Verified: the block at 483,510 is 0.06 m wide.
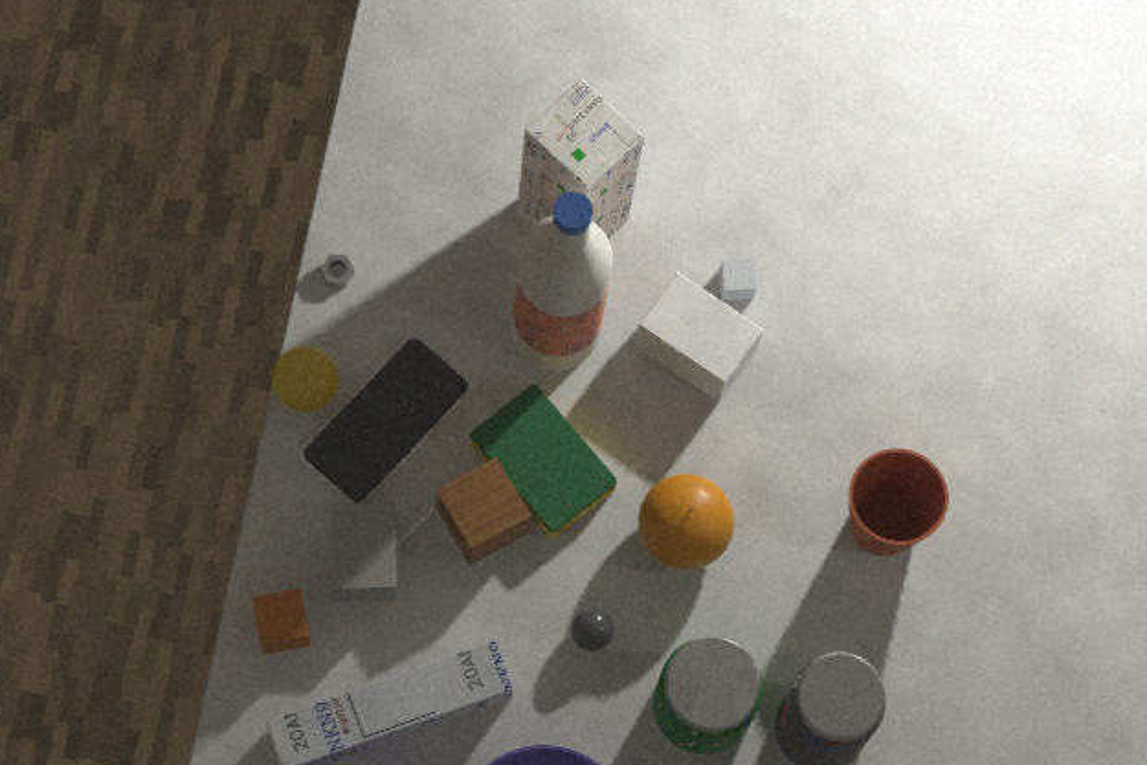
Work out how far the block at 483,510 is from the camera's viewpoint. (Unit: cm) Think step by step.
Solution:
Real size ≈ 6.0 cm, as given
Edges: (451, 530), (516, 492)
Size in pixels = √((516 − 451)² + (530 − 492)²) = 75 px
Focal length ≈ 3290 px
Depth = focal length × real size ÷ size in pixels = 3290 × 6.0 ÷ 75 = 263.2 cm
